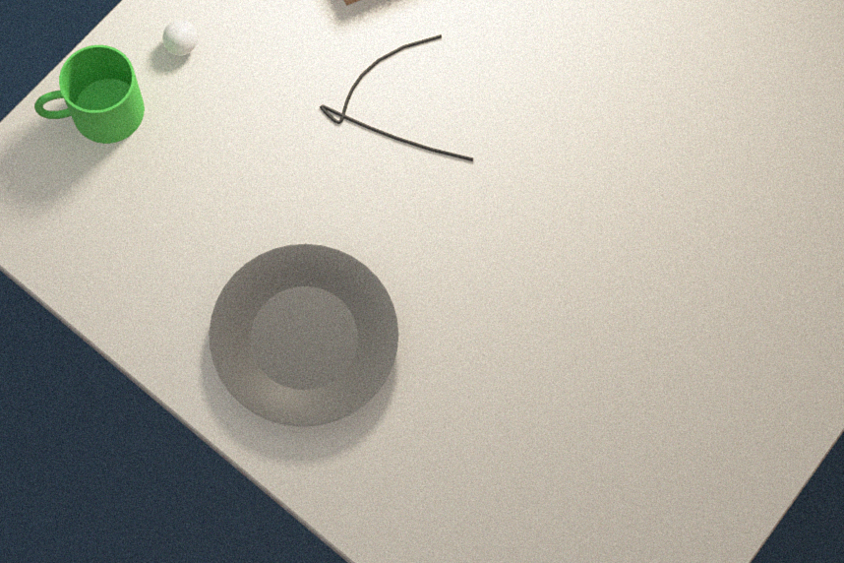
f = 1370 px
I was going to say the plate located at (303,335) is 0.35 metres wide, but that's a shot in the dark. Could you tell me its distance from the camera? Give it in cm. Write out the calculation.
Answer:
True size: about 21.1 cm
Opposite edges: (210, 335), (397, 335)
Size in the image = 397 - 210 = 187 px
Depth = focal length * true size / size in the image = 1370 * 21.1 / 187 = 154.6 cm
